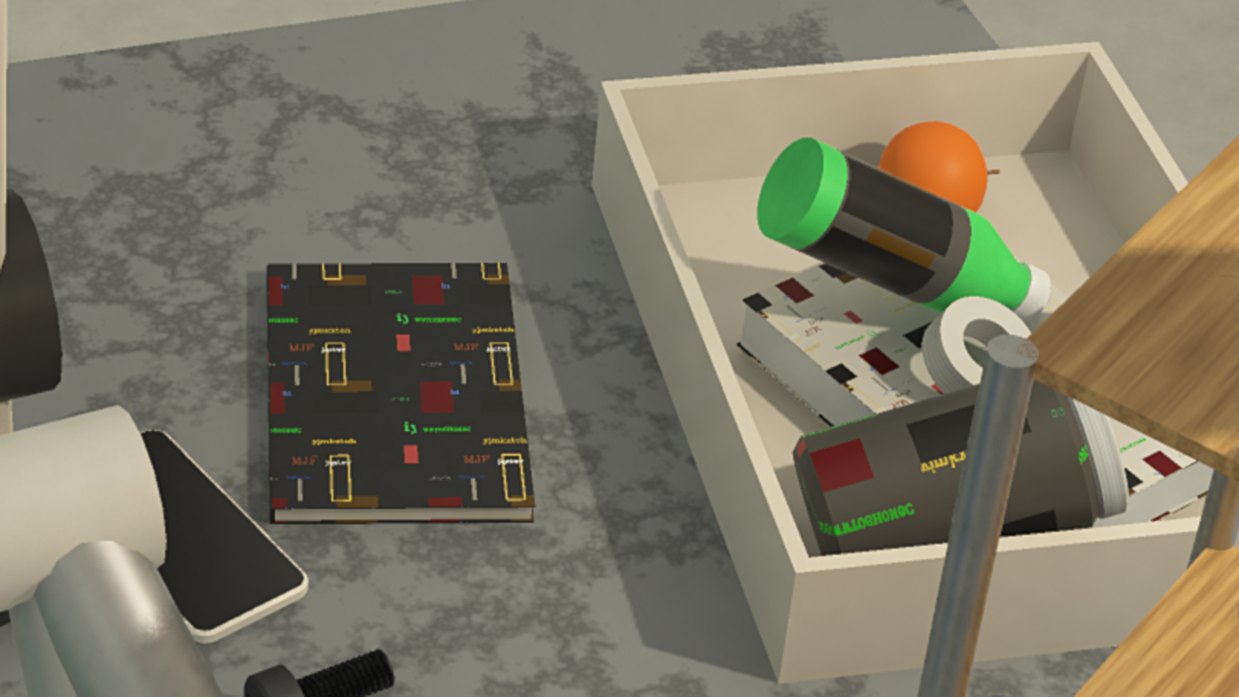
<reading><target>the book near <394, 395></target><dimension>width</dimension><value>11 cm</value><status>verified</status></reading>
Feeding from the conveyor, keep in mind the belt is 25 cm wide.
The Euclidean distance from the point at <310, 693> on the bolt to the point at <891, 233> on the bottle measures 32 cm.
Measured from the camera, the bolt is 113 cm away.
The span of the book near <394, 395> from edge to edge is 11 cm.
